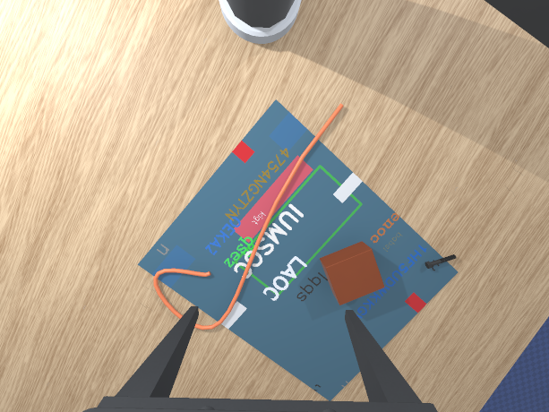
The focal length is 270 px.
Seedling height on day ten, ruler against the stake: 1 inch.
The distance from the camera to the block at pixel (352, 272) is 13.1 inches.
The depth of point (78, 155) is 12.6 inches.
